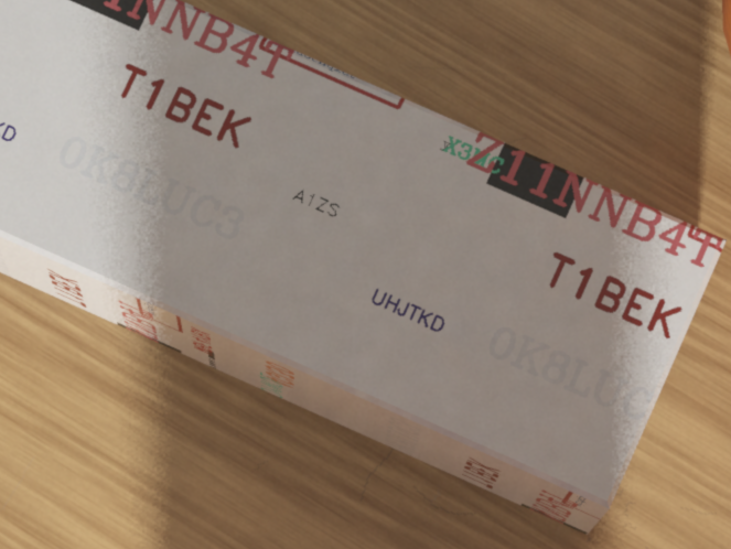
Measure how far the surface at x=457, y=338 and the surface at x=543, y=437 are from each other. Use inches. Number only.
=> 0.7
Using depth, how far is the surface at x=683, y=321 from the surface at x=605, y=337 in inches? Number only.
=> 0.5
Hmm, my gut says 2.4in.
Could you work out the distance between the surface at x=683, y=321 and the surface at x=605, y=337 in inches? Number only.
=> 0.5
